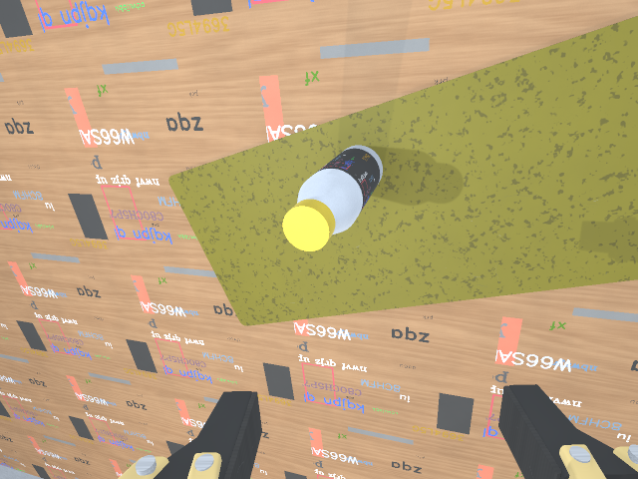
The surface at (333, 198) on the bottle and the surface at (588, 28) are 8.7 in apart.
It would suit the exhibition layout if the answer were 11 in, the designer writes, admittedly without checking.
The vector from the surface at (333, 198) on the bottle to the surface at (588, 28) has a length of 8.7 in.
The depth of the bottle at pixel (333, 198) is 9.1 in.
